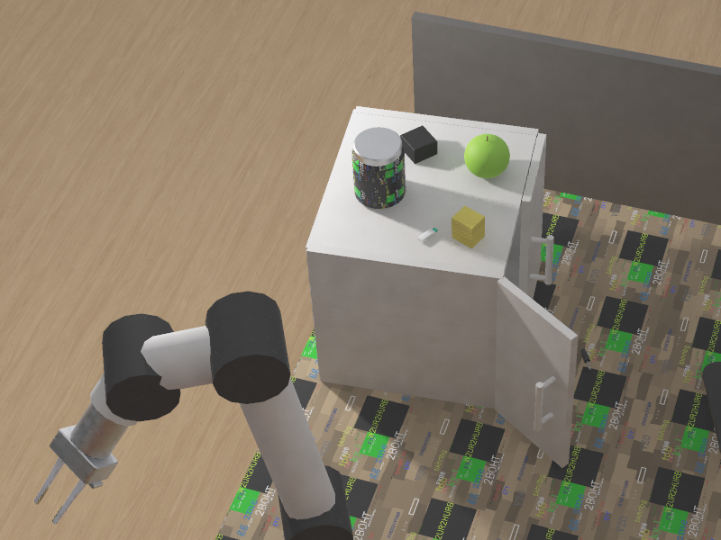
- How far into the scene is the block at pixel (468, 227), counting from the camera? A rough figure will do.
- Approx. 8 ft.
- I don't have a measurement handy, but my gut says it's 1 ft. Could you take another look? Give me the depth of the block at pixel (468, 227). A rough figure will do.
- Approx. 8 ft.
